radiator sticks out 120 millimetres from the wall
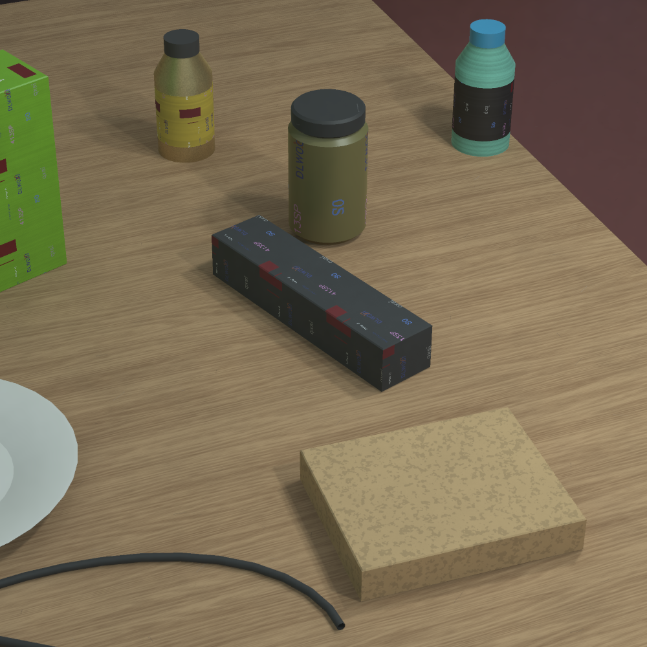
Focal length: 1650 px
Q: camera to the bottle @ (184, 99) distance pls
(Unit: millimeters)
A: Roughly 1390 millimetres from the viewpoint.
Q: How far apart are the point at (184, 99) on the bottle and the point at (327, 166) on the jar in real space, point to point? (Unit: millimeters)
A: The distance is about 185 millimetres.
